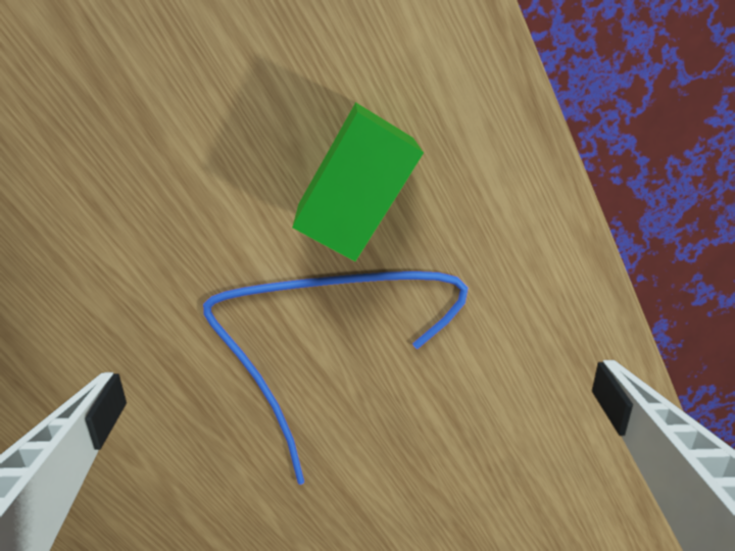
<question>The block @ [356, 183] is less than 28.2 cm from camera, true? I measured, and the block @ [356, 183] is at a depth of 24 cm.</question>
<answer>Yes.</answer>
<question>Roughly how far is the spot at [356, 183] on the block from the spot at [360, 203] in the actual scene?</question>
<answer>About 1 cm.</answer>
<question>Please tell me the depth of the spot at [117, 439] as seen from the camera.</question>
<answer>About 34 cm.</answer>
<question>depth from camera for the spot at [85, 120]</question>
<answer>About 26.2 cm.</answer>
